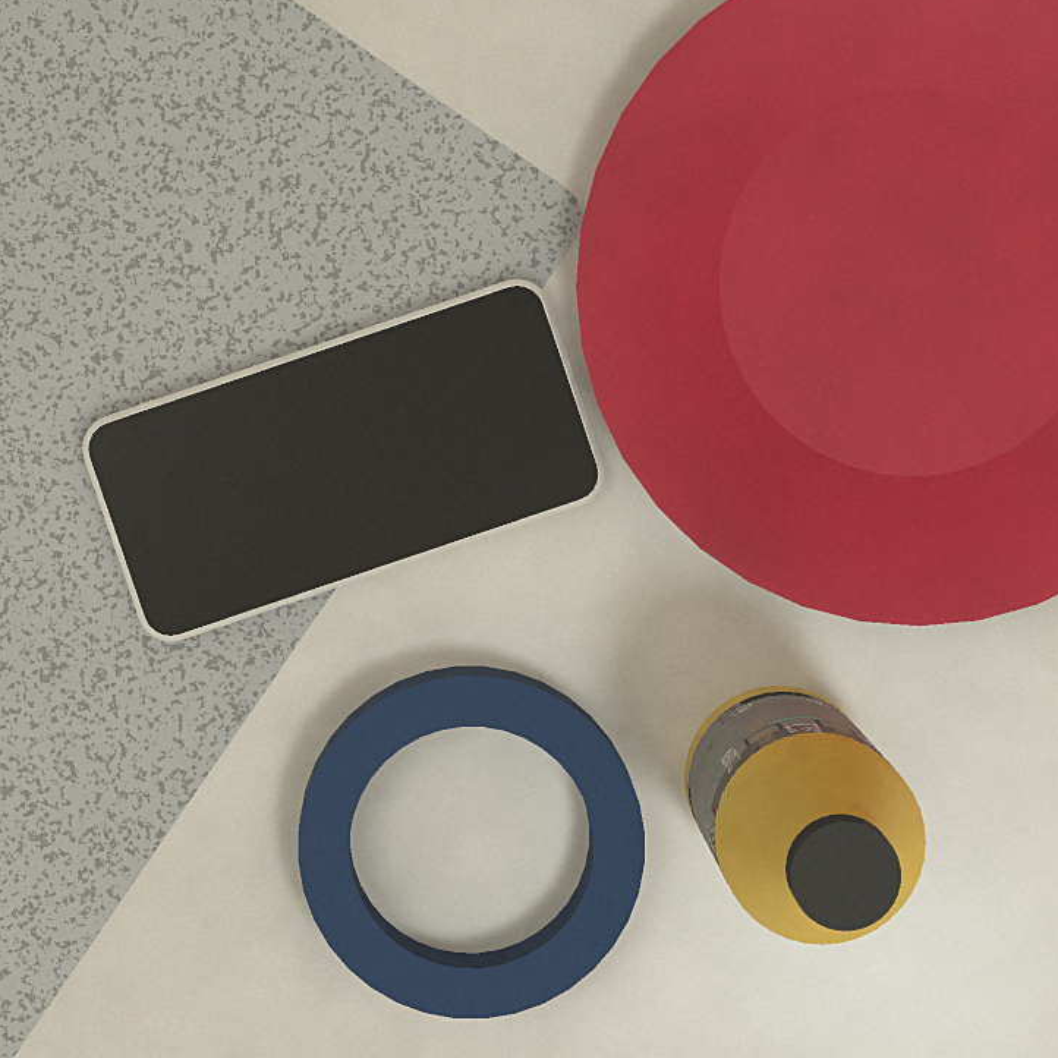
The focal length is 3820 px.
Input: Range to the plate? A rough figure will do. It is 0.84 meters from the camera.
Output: 0.84 meters
